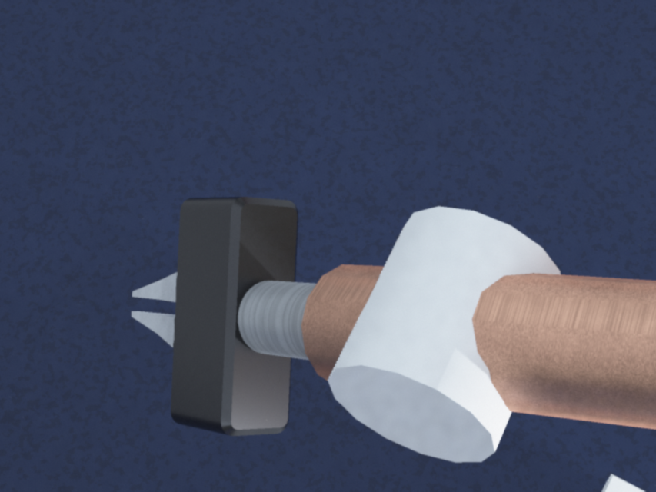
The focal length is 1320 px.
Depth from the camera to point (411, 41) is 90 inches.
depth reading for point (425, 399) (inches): 22.5
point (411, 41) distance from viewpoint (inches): 90
